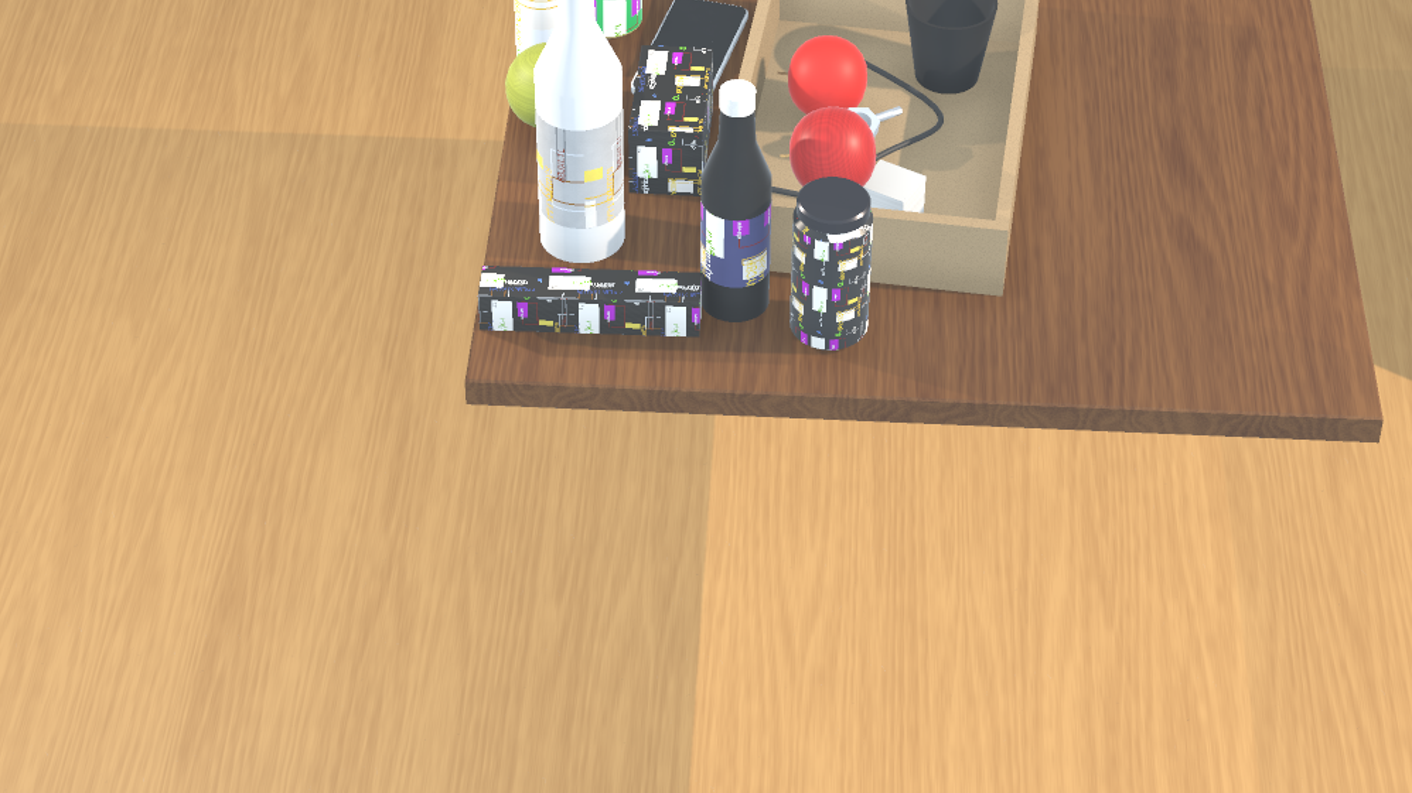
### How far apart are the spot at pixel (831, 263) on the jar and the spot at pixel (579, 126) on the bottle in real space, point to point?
Around 0.25 m.

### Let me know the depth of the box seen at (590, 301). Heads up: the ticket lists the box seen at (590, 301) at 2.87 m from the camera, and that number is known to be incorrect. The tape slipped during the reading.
Around 2.63 m.

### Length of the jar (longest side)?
Around 0.15 m.

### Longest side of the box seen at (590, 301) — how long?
Around 0.19 m.

